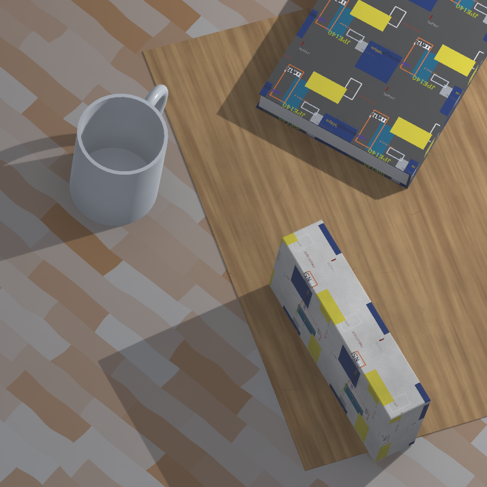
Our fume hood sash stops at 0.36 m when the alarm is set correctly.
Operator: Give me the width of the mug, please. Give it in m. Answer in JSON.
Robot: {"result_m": 0.07}
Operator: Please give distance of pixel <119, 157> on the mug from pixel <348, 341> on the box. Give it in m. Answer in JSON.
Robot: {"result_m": 0.28}
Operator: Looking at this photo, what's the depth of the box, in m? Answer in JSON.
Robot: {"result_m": 2.88}
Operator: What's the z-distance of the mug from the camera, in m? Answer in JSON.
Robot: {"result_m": 3.02}
